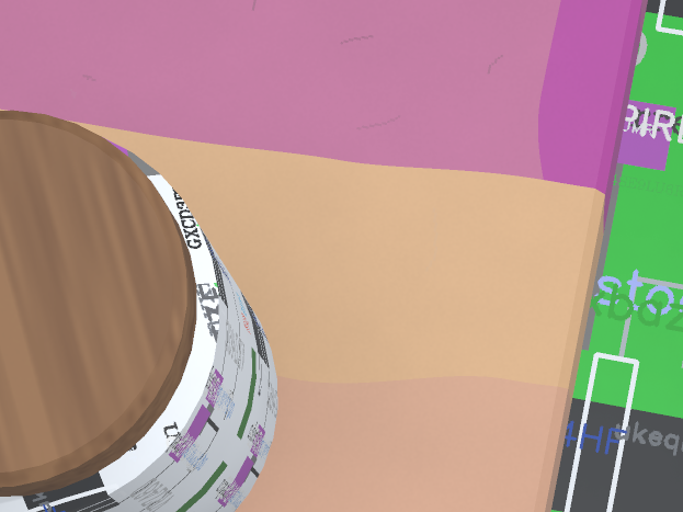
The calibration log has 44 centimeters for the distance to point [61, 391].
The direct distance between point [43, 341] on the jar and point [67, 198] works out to 2 centimeters.
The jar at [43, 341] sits 44 centimeters from the camera.
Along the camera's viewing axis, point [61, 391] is 44 centimeters out.
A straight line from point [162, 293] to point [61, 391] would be 2 centimeters long.
